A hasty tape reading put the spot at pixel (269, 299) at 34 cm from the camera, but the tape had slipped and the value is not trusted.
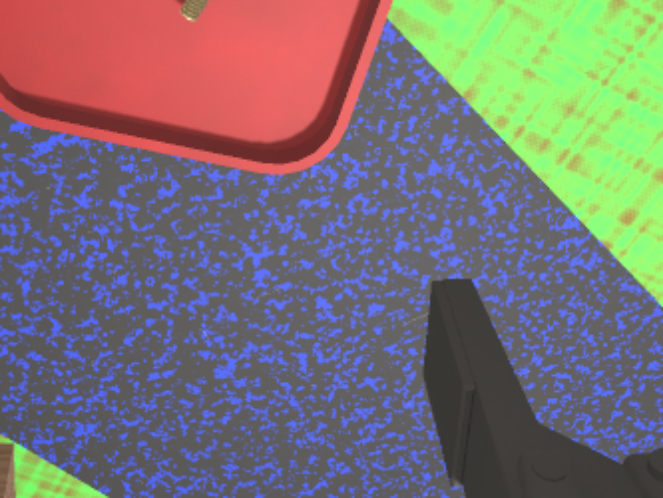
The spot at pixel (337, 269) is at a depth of 45 cm.
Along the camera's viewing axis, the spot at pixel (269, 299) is 45 cm out.
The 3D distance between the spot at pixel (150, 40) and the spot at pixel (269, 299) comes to 14 cm.
